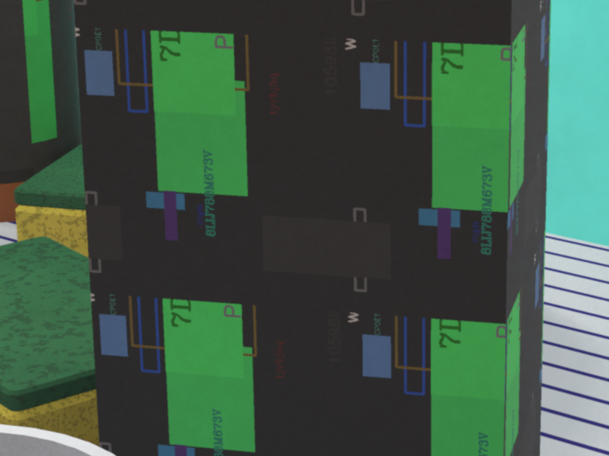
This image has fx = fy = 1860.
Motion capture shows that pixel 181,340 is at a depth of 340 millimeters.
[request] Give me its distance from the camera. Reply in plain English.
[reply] The distance between the lens and pixel 181,340 is 340 millimeters.
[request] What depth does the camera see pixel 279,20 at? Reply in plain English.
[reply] Pixel 279,20 sits 316 millimeters from the camera.
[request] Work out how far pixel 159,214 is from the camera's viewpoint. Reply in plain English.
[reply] In camera coordinates, pixel 159,214 has a depth of 333 millimeters.
